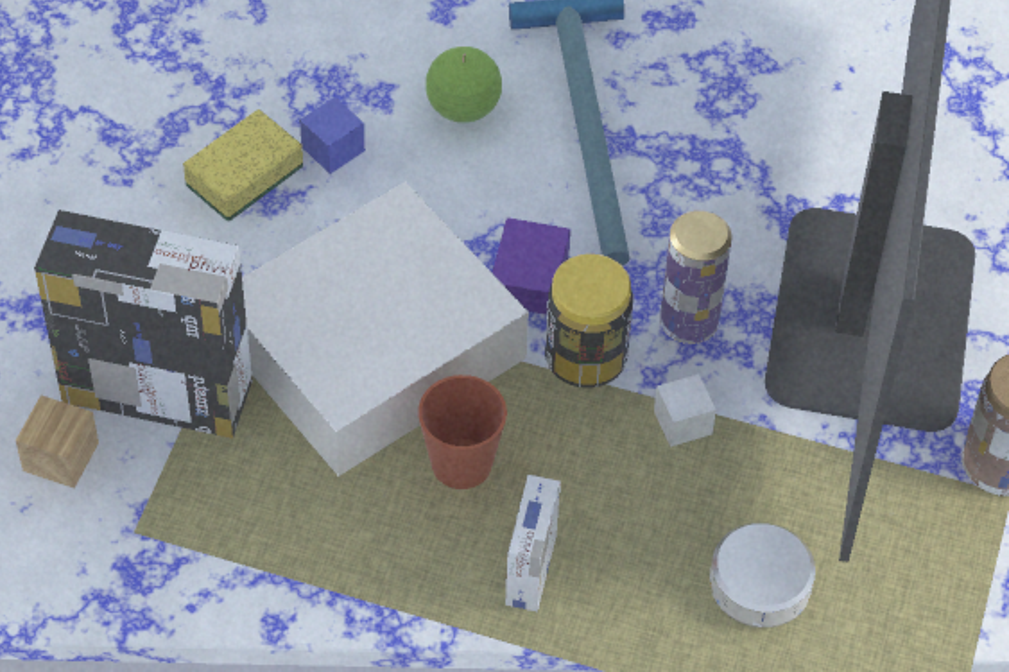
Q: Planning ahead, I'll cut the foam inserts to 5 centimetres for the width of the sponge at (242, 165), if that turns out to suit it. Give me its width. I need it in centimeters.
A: 7 centimetres
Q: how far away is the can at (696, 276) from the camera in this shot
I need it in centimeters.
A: 228 centimetres
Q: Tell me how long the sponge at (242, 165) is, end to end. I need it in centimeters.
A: 10 centimetres
